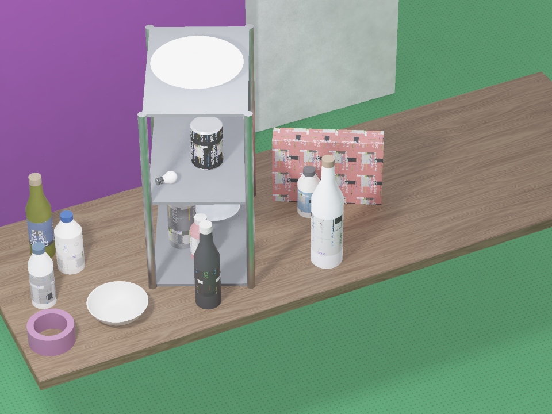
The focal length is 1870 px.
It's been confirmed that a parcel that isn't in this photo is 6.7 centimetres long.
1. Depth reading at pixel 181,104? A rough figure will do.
413 centimetres
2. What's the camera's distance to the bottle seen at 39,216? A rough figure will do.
440 centimetres
